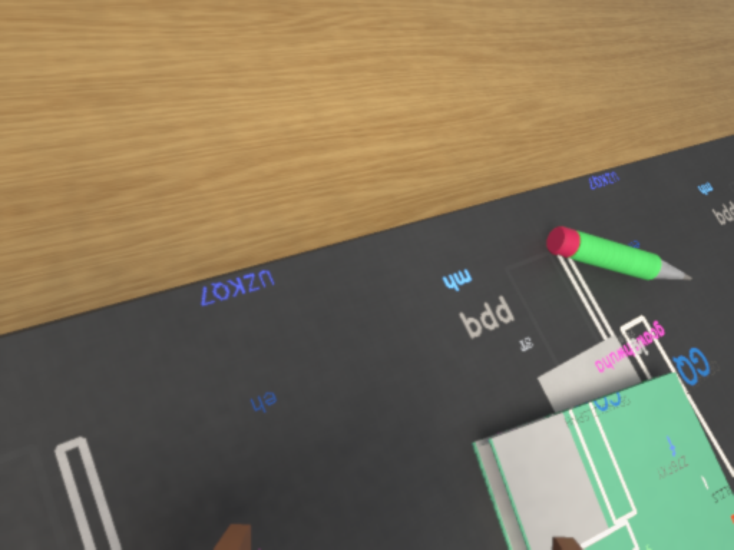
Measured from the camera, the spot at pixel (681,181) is 383 mm away.
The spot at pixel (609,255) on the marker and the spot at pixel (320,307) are 171 mm apart.
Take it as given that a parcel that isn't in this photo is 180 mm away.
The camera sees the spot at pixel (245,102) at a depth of 1233 mm.
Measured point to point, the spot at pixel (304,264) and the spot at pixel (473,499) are 121 mm apart.
